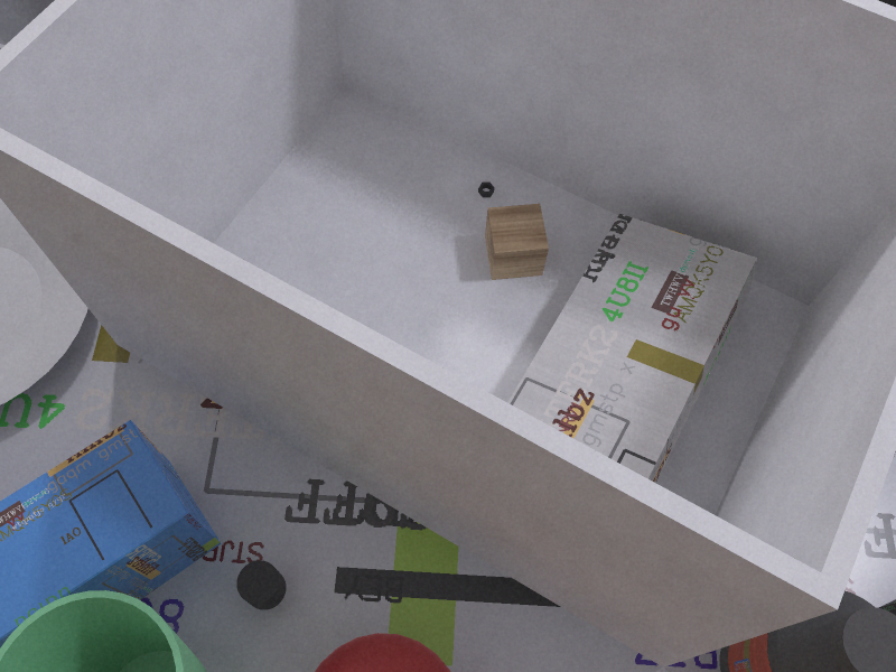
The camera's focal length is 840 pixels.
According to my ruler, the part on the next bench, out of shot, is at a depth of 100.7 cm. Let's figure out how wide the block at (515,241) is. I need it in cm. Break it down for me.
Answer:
Depth ≈ 53.4 cm
Edge pixels: (487, 244), (546, 238)
Size in pixels = √((546 - 487)² + (244 - 238)²) = 59 px
True size = depth × size in pixels / focal length = 53.4 × 59 / 840 = 3.8 cm
